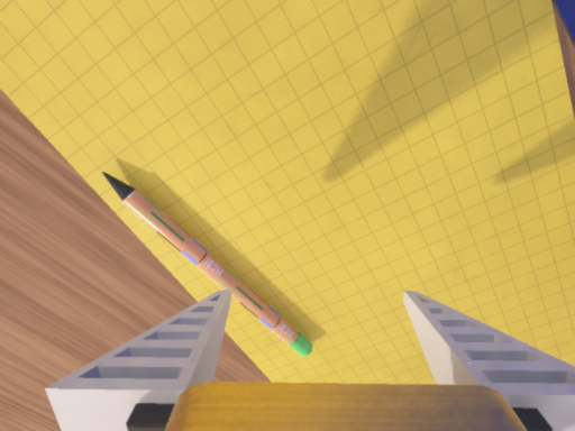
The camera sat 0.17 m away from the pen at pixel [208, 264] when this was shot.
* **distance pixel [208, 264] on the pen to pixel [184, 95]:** 0.08 m
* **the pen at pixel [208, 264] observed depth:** 0.17 m
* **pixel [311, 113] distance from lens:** 0.14 m
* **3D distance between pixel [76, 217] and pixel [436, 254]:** 0.2 m
